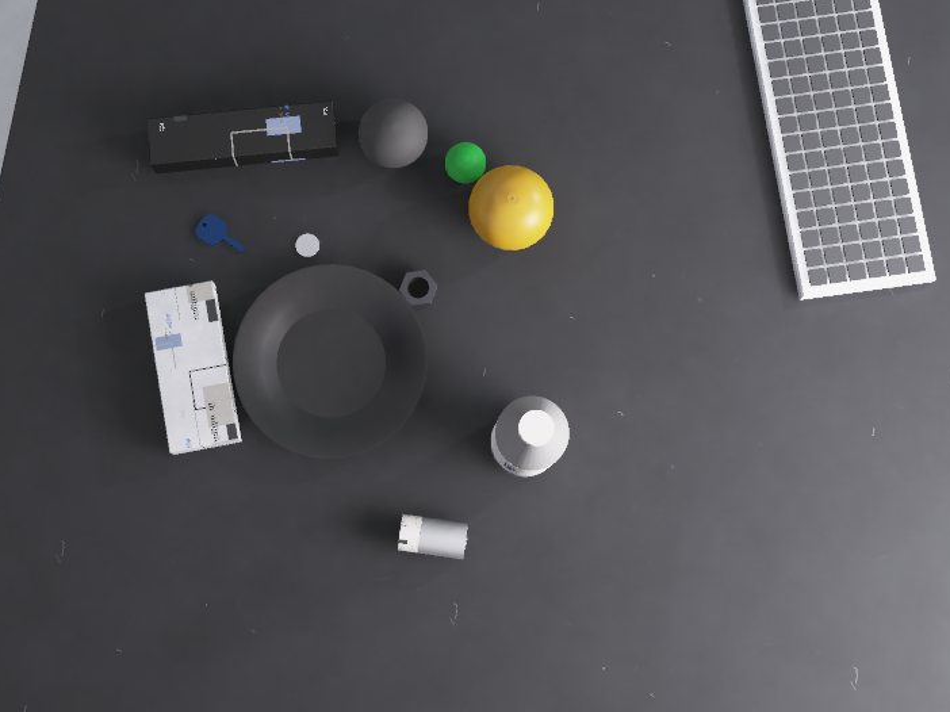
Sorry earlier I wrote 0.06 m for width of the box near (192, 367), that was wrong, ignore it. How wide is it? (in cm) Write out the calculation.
Depth ≈ 154.3 cm
Opposite edges: (157, 373), (227, 361)
Span in pixels = √((227 - 157)² + (373 - 361)²) = 71 px
Focal length ≈ 1650 px
True span = depth × span in pixels / focal length = 154.3 × 71 / 1650 = 6.6 cm
